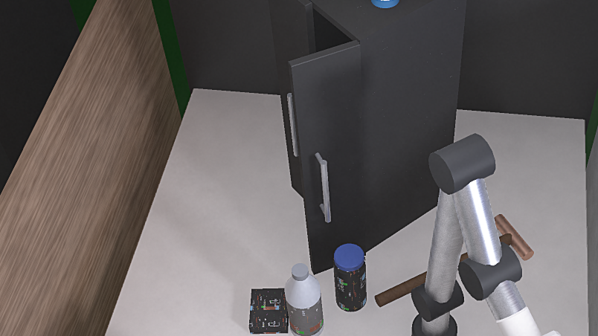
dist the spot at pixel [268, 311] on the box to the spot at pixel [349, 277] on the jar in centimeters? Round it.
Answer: Approximately 19cm.
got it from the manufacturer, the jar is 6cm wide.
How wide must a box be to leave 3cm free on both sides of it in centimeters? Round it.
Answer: 12cm.
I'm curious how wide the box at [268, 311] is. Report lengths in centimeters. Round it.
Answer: Approximately 7cm.
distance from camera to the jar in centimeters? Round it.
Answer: Approximately 170cm.
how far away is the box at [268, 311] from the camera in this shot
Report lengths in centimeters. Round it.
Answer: Approximately 177cm.
